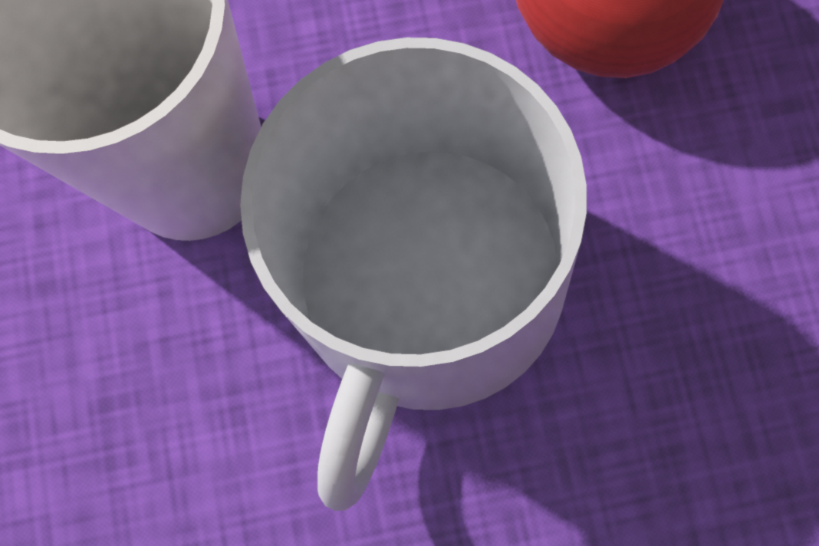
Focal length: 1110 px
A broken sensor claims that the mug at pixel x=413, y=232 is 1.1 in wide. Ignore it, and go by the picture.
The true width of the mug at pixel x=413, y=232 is 3.3 in.
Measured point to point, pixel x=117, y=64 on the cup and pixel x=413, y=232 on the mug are 4.3 in apart.
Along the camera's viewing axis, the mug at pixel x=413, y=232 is 14.6 in out.
